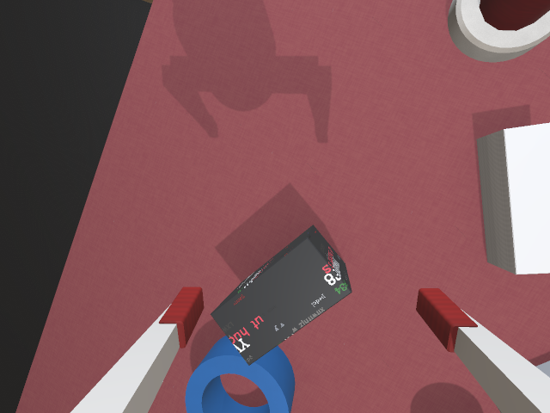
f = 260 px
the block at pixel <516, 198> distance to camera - 22 cm
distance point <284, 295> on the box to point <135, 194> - 24 cm
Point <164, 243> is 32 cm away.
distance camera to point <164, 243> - 32 cm
